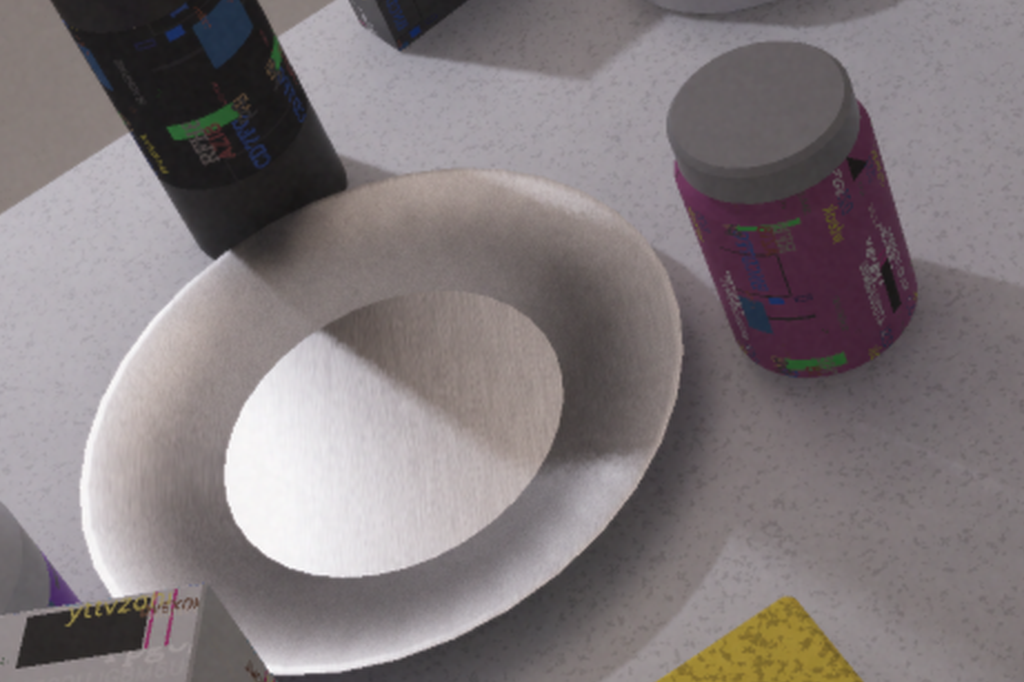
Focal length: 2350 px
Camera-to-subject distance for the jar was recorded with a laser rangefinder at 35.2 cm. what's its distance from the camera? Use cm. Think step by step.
Distance ≈ 35.2 cm (as stated)
No estimate is needed, so the answer is 35.2 cm.
